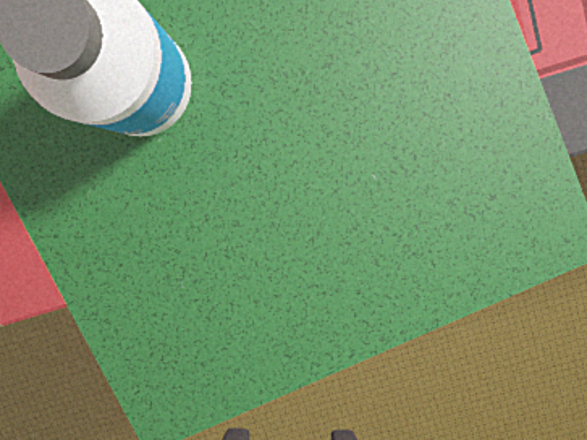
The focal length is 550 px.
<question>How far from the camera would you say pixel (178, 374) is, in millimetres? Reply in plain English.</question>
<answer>Maybe 302 millimetres.</answer>
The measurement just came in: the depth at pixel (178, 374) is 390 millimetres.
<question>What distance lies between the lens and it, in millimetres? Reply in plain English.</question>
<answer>That's 390 millimetres.</answer>
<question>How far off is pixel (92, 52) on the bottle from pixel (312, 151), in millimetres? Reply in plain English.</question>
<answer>Straight line: 170 millimetres.</answer>
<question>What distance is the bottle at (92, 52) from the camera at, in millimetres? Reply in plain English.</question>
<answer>It's 243 millimetres away.</answer>
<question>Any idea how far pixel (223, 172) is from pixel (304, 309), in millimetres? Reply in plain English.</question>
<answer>111 millimetres</answer>
